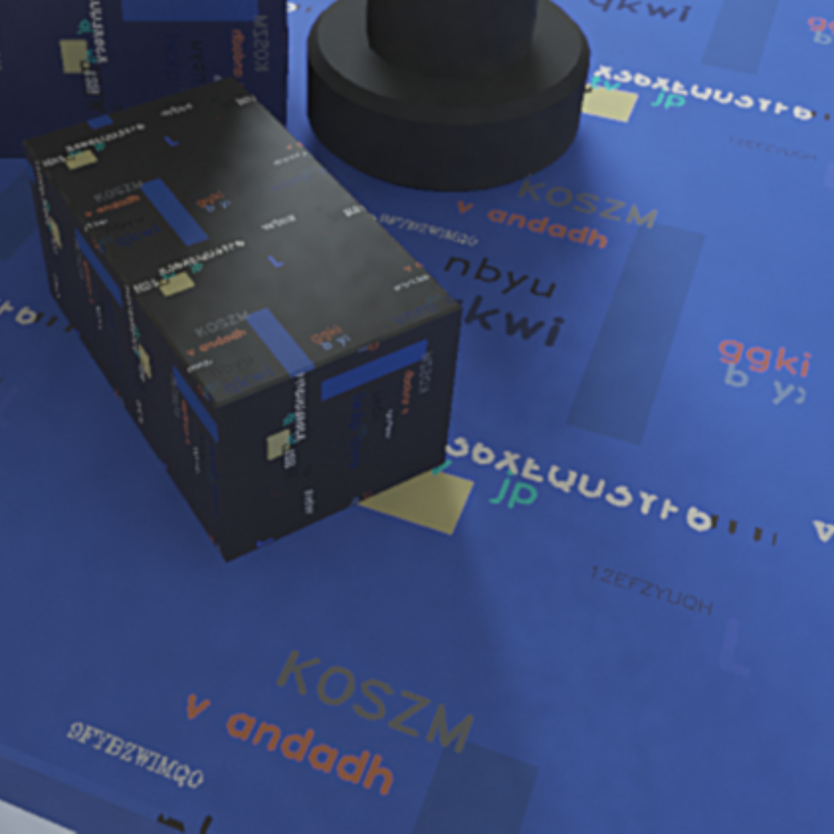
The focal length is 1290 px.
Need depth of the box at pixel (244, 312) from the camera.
About 0.319 meters
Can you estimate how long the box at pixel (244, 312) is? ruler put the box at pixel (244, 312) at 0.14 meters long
0.14 meters
